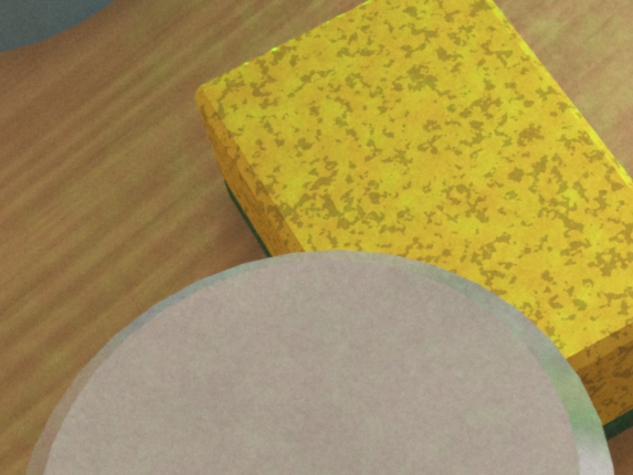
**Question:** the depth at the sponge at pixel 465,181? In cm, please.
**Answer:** approximately 33.3 cm

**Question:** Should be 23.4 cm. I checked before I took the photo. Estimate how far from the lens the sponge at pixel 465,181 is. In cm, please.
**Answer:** 23.4 cm

